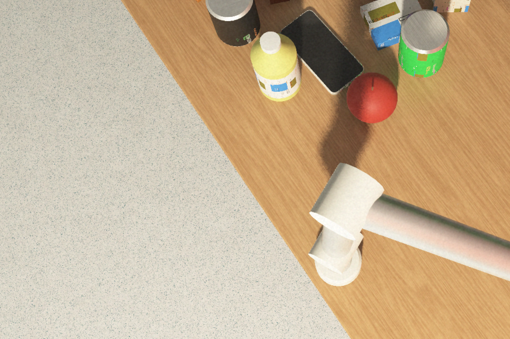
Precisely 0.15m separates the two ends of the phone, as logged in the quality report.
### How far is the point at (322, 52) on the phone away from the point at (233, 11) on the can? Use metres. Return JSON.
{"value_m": 0.18}

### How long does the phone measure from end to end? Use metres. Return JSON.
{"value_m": 0.15}

